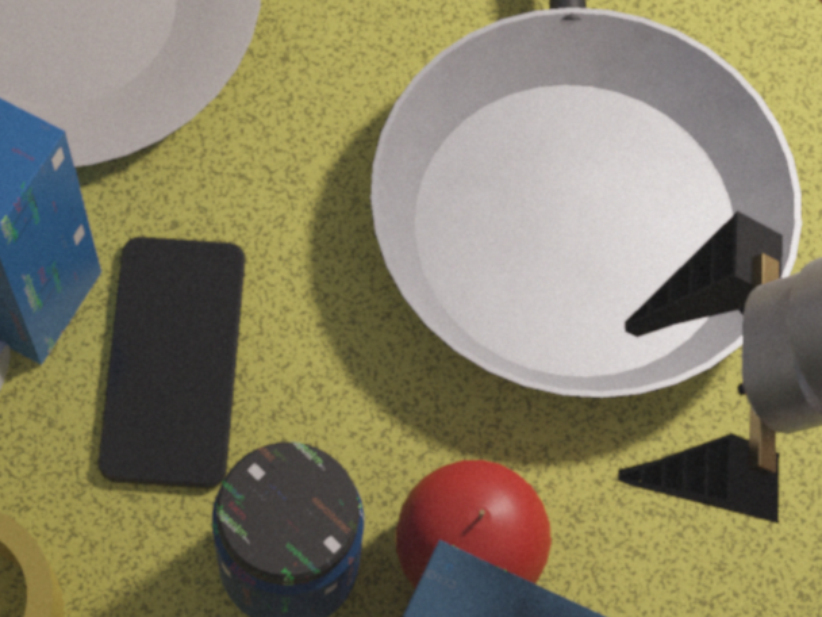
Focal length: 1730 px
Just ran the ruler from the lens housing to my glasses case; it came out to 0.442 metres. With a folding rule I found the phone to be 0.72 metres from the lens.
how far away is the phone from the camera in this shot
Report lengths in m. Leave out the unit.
0.72
